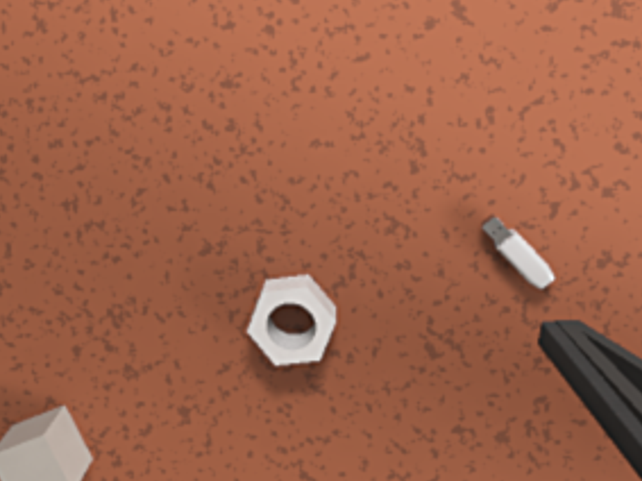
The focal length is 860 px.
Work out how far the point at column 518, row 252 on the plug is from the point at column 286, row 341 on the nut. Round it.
12cm
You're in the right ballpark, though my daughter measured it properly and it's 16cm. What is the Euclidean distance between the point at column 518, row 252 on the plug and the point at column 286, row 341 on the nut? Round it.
16cm, going by the figure you gave.
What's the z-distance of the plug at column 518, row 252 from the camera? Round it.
The camera is 57cm from the plug at column 518, row 252.
